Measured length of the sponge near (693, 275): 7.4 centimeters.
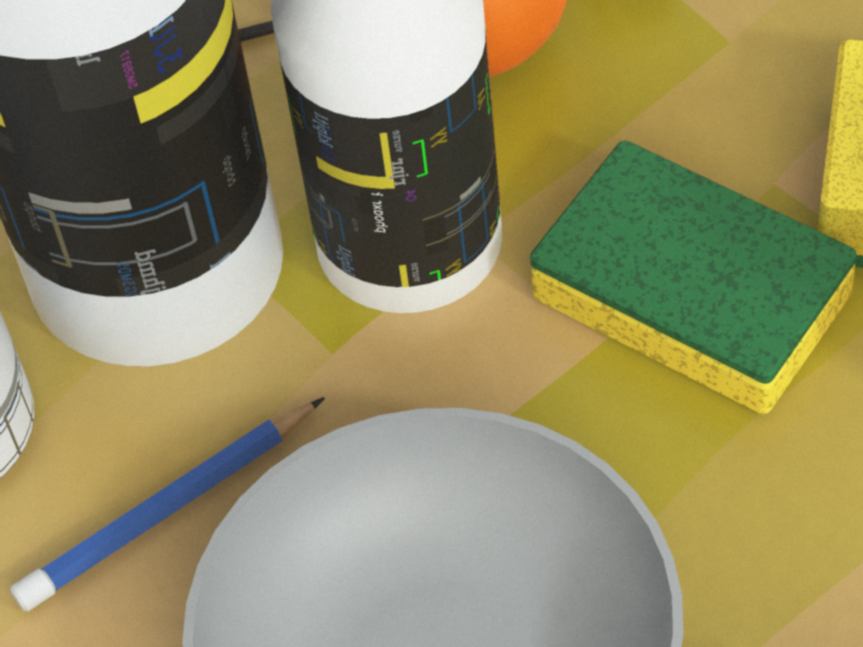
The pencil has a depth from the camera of 57.7 centimeters.
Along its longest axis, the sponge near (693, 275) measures 7.4 centimeters.
